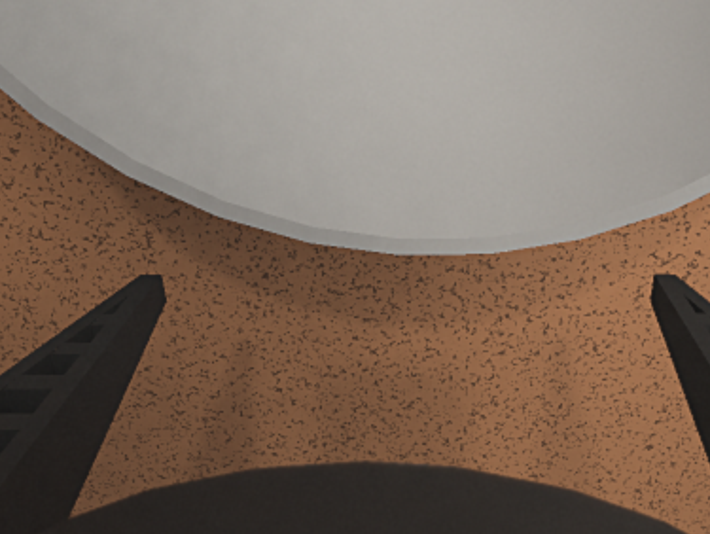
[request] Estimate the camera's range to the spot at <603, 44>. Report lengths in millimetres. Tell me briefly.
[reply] I'd estimate 129 mm.
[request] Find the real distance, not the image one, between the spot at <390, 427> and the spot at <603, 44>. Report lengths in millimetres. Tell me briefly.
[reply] Roughly 131 mm.
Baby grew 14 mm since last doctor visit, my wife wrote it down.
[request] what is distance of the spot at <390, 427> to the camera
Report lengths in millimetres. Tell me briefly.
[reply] Around 221 mm.
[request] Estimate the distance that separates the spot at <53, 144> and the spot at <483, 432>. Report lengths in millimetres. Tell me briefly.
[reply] Around 137 mm, point to point.
